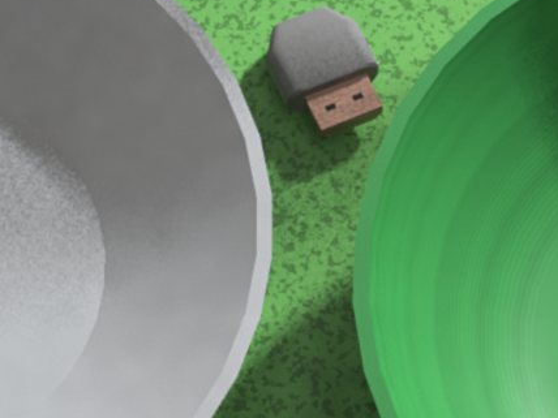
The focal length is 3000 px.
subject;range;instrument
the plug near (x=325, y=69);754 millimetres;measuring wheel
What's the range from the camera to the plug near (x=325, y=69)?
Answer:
You said it's 754 millimetres.
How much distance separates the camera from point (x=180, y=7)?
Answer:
741 millimetres from the camera.
